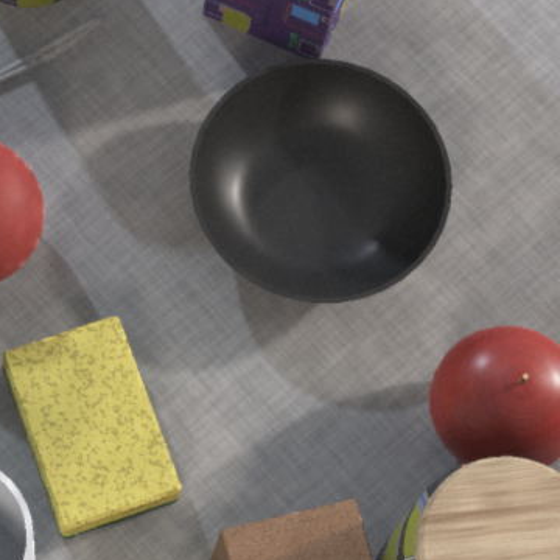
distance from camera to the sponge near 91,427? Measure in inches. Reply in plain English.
Seen from the camera, the sponge near 91,427 lies at a depth of 40.5 in.
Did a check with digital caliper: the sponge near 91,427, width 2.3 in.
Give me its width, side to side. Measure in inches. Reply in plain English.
Edge to edge, the sponge near 91,427 spans 2.3 in.
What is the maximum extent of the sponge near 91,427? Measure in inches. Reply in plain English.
The overall length of the sponge near 91,427 works out to 3.6 in.
